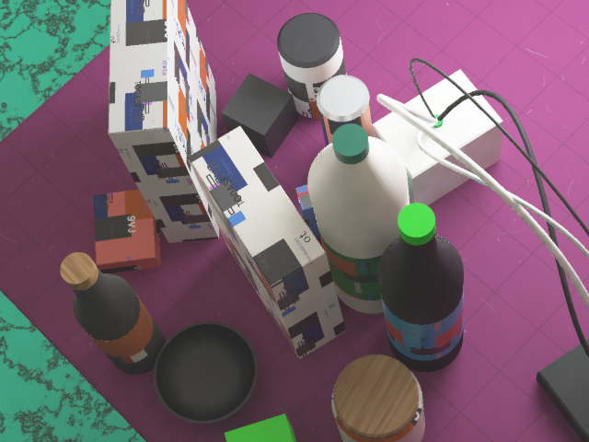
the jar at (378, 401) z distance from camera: 45.4 inches
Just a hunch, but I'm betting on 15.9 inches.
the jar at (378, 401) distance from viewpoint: 45.4 inches
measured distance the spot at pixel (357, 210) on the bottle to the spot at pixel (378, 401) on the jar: 7.4 inches
